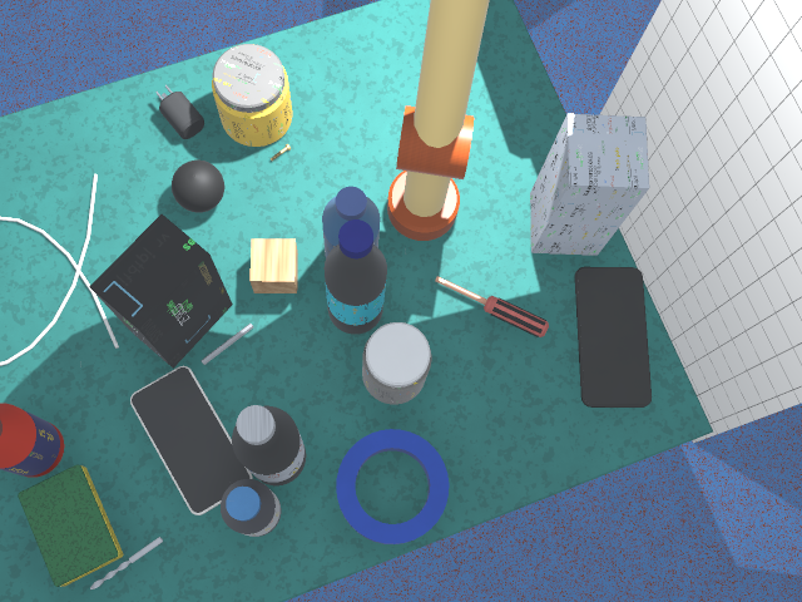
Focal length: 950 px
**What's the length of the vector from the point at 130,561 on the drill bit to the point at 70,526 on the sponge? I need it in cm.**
About 6.8 cm

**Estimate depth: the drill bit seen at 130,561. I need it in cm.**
About 94.5 cm

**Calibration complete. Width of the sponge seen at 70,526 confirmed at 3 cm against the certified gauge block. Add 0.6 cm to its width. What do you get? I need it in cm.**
3.6 cm

